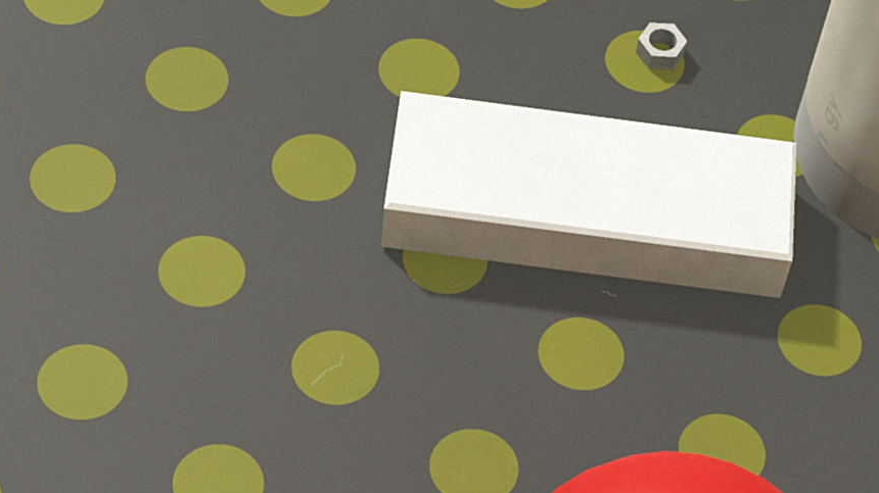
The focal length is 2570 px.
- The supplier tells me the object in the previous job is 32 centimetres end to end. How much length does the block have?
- 8.6 centimetres.
